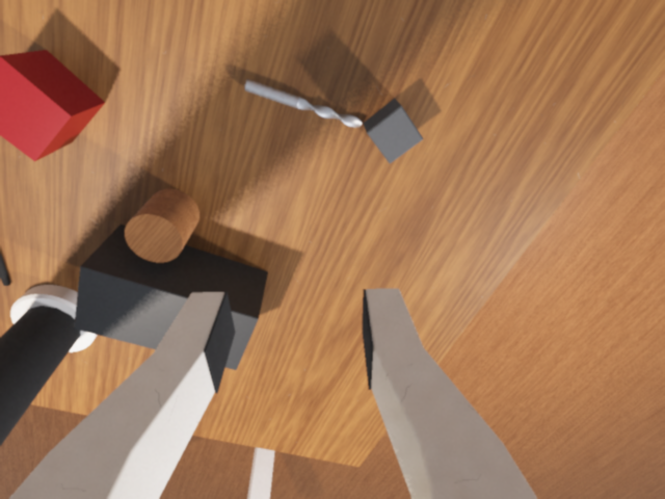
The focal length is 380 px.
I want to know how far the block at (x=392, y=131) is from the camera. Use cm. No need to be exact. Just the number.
32
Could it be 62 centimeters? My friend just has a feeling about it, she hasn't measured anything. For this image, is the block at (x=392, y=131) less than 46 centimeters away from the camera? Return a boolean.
true
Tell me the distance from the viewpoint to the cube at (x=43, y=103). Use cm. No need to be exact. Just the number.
28
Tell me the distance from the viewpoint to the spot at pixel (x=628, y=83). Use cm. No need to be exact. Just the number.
33
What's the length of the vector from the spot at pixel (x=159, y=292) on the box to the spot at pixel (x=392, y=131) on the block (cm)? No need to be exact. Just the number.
25
